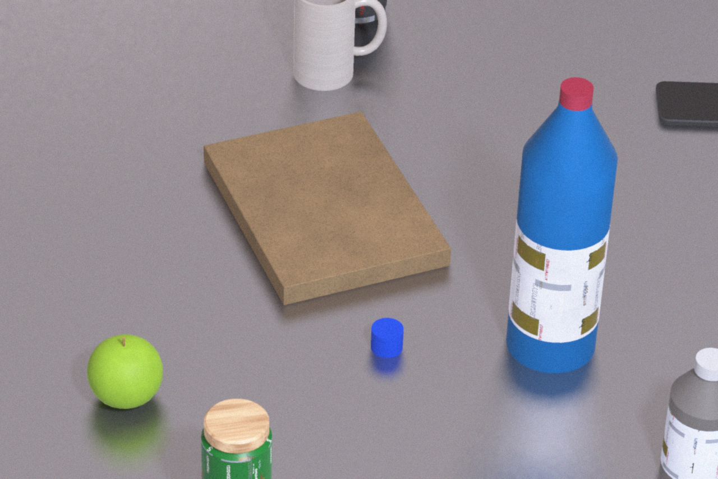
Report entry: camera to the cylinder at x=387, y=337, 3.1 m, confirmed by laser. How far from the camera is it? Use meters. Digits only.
3.1

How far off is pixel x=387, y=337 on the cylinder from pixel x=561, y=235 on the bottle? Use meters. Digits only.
0.28

